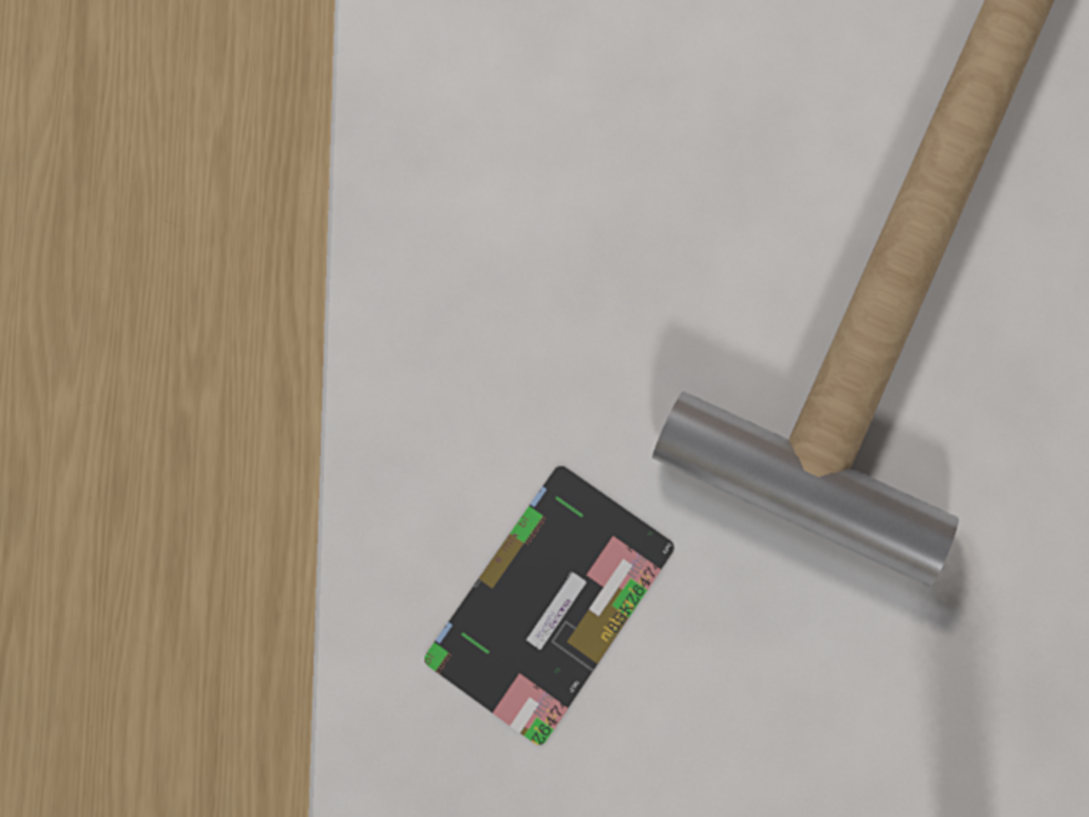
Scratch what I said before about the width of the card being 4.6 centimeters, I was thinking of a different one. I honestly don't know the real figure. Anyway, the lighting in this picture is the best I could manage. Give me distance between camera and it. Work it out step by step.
Real size ≈ 5.4 cm
Opposite edges: (488, 562), (608, 646)
Apparent size = √((608 − 488)² + (646 − 562)²) = 146 px
Focal length ≈ 1450 px
Distance from the camera = focal length × real size ÷ apparent size = 1450 × 5.4 ÷ 146 = 53.6 cm
